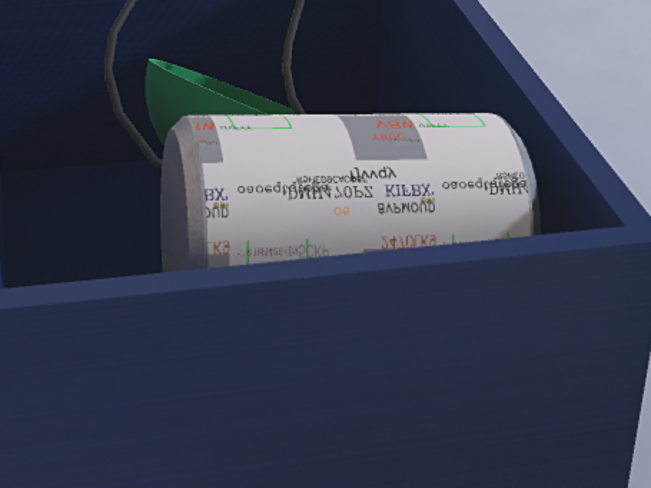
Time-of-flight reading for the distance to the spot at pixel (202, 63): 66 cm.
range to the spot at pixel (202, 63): 66 cm
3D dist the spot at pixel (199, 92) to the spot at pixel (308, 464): 16 cm
